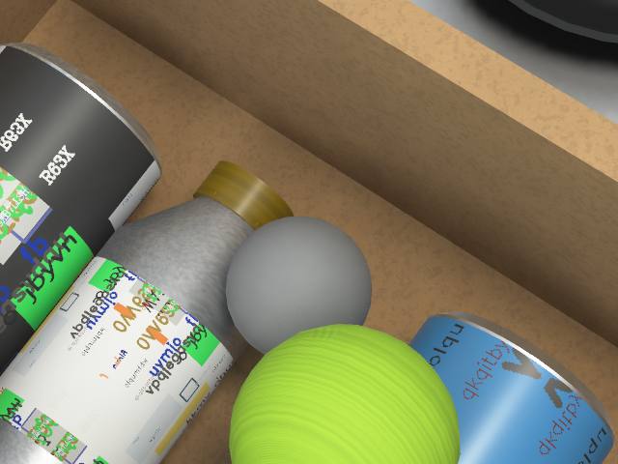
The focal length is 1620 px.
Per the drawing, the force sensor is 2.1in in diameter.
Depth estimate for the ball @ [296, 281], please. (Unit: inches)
~17.8in.
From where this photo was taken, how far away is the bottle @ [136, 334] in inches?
~18.5in.
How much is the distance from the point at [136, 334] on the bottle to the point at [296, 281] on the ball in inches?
~2.1in.
